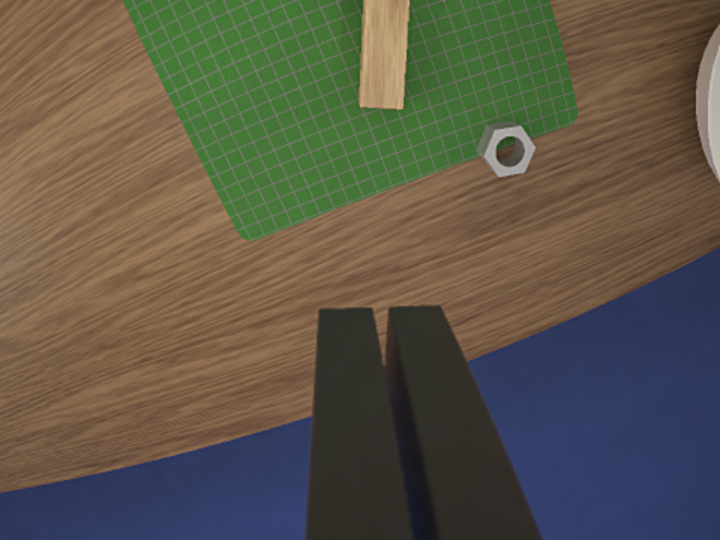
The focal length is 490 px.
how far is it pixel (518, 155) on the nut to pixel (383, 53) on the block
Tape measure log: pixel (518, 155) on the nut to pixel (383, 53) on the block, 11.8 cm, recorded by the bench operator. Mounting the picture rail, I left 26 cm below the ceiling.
11.8 cm

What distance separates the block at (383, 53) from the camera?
around 27.6 cm

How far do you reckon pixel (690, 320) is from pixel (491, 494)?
around 67.4 cm

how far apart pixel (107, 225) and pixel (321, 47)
around 20.5 cm

